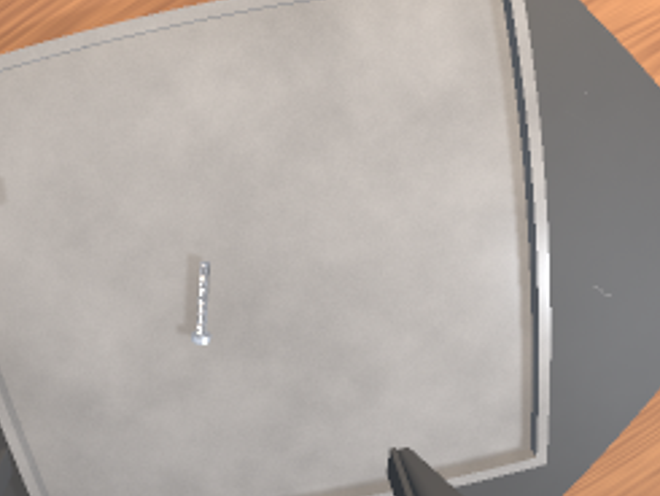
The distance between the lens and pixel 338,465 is 28.4 centimeters.
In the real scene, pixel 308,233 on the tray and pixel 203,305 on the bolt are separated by 4.8 centimeters, point to point.
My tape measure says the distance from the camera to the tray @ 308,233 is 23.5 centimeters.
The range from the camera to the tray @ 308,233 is 23.5 centimeters.
